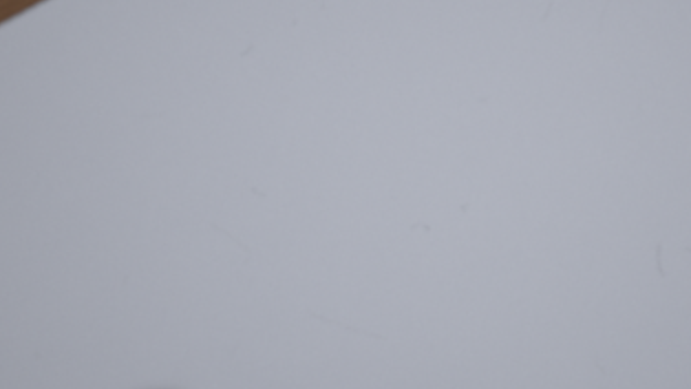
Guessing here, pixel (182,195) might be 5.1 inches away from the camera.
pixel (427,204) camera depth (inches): 7.2
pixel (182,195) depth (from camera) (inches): 6.8
